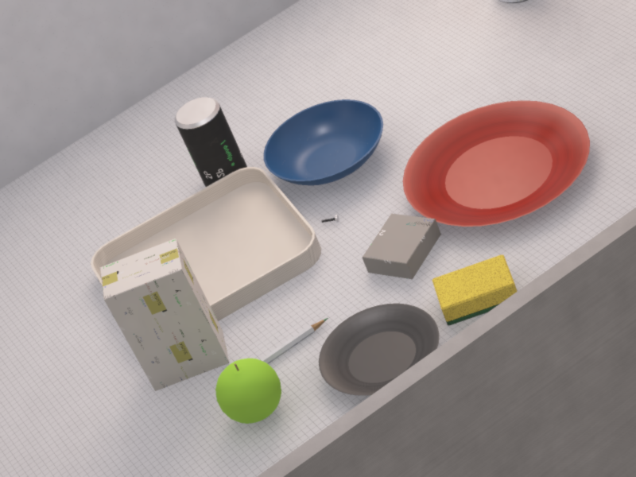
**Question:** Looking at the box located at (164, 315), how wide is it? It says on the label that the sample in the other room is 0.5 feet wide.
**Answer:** 0.4 feet.

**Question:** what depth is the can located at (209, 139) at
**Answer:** 7.2 feet.

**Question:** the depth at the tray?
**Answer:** 7.1 feet.

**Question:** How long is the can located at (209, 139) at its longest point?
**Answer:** 0.4 feet.

